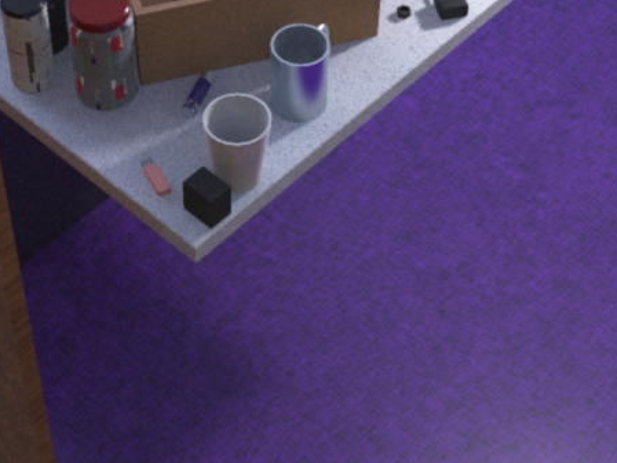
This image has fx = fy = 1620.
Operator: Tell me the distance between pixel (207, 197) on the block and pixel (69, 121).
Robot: About 0.23 m.
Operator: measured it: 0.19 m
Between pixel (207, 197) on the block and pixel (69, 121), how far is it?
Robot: 0.19 m.
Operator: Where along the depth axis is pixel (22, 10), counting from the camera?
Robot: About 1.49 m.
